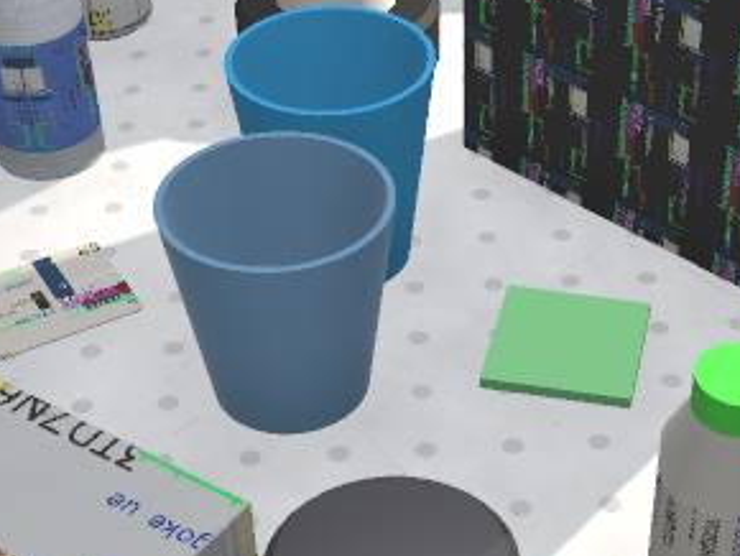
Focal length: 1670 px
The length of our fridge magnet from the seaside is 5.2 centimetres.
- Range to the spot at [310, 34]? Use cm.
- Its depth is about 70.2 centimetres.
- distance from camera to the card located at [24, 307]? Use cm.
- Close to 70.2 centimetres.
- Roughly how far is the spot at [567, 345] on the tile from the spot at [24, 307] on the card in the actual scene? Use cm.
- Somewhere around 22.6 centimetres.
